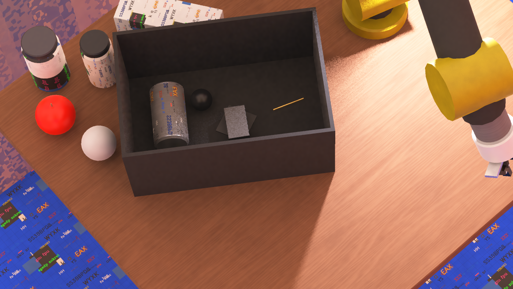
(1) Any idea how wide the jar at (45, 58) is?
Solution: About 0.07 meters.
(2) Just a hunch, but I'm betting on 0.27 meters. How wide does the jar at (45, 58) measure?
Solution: About 0.07 meters.
